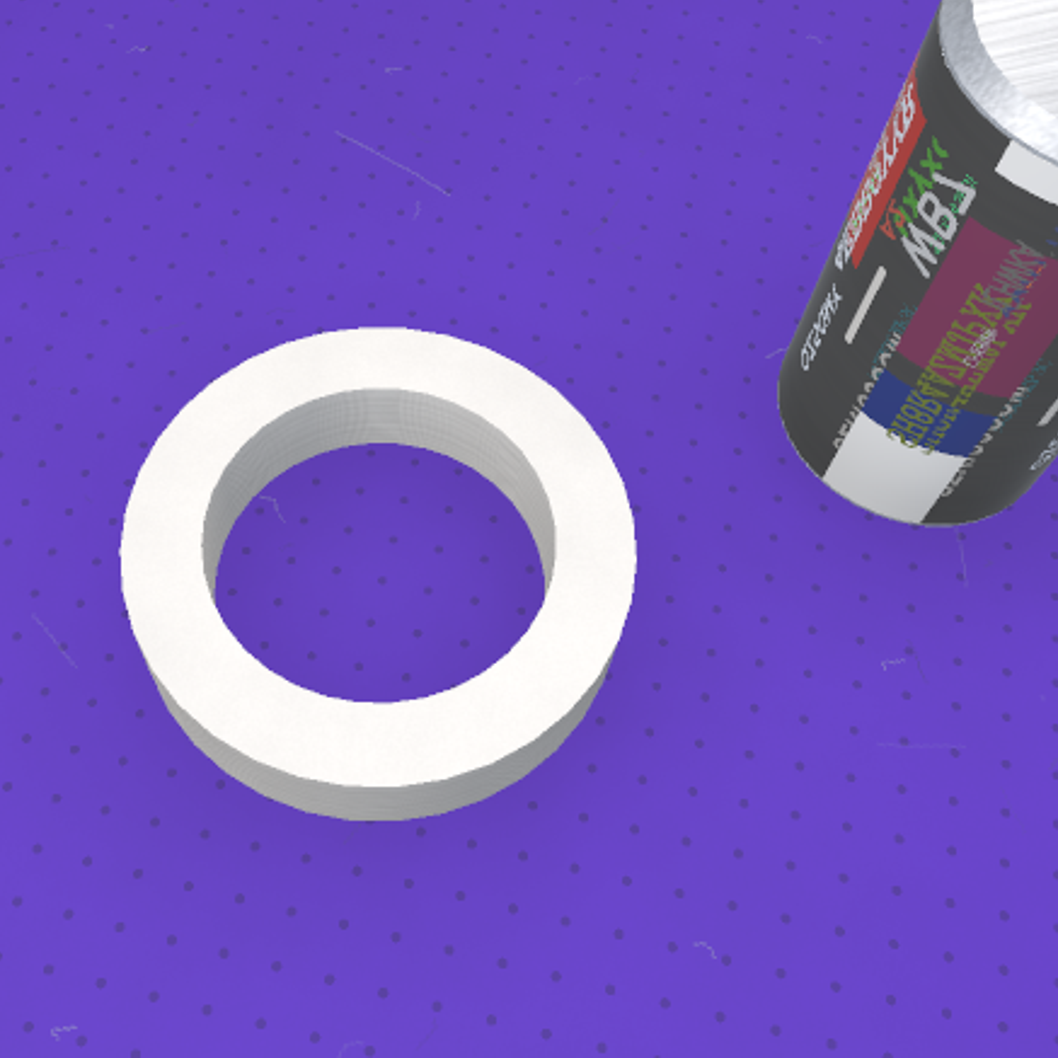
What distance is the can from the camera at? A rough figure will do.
approx. 23 cm

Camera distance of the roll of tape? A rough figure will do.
approx. 31 cm

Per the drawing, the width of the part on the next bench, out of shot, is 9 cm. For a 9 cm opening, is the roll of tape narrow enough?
no

